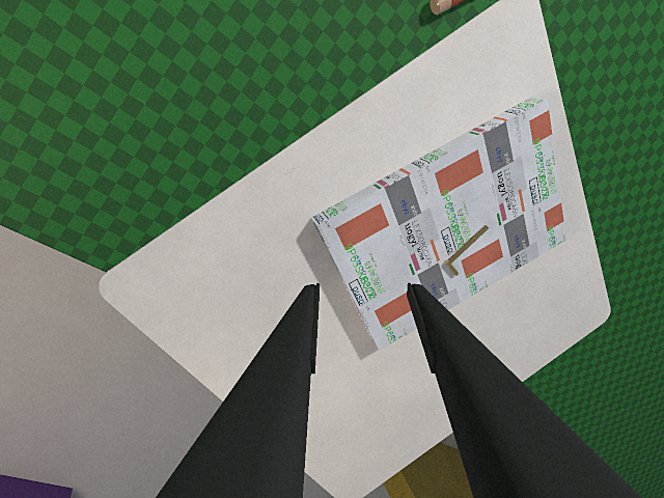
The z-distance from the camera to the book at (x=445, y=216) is 353 mm.
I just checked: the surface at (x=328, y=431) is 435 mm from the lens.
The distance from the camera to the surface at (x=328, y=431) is 435 mm.
